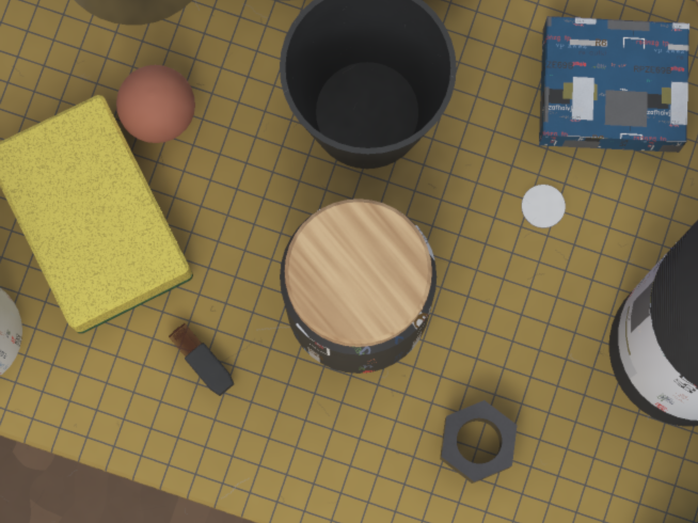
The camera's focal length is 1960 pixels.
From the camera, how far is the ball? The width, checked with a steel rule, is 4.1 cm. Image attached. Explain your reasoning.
True size = 4.1 cm (as stated)
Opposite edges: (116, 104), (194, 104)
Size in the image = 194 - 116 = 78 px
Distance = focal length * true size / size in the image = 1960 * 4.1 / 78 = 103.0 cm
